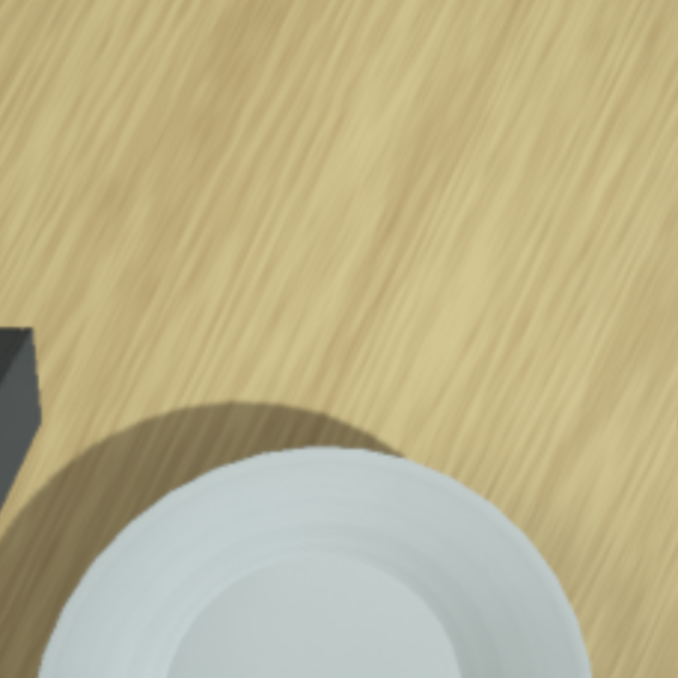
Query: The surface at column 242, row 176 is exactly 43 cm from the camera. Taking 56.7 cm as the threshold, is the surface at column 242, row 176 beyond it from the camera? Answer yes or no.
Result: no
